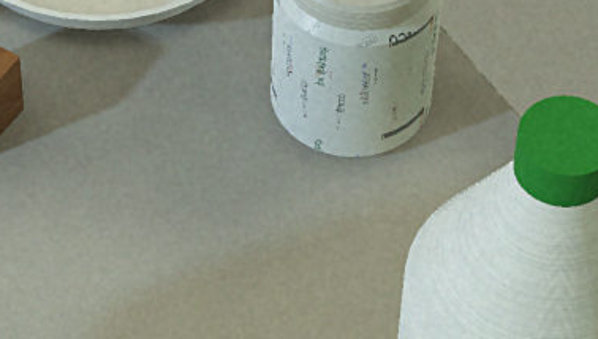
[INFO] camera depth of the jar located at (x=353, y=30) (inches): 45.2
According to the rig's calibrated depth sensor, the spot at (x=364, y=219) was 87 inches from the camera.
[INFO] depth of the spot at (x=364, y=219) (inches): 87
